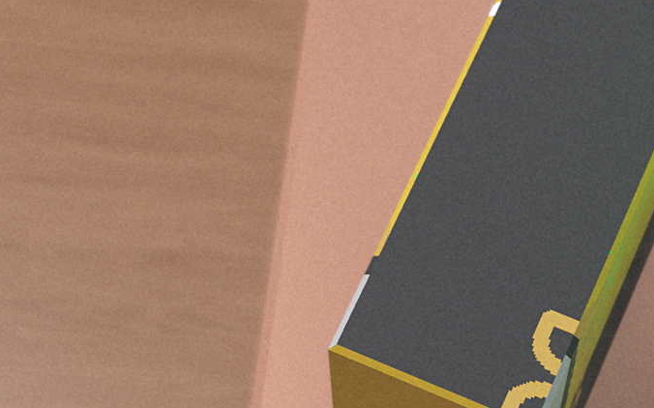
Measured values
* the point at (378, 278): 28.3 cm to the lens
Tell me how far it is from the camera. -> 28.3 cm
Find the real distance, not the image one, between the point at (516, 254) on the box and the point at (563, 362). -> 1.6 cm
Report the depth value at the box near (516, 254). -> 28.4 cm
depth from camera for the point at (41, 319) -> 120.5 cm
